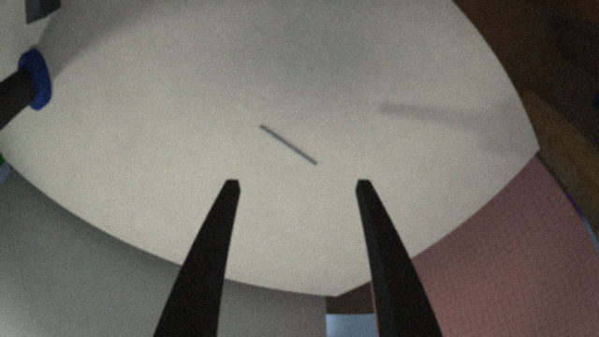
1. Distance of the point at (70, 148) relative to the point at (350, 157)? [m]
0.408 meters
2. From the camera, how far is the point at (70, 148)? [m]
0.198 meters
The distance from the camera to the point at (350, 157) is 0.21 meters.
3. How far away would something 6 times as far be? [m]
1.26 meters
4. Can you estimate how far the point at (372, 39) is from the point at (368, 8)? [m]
0.024 meters
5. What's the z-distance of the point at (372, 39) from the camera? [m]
0.134 meters
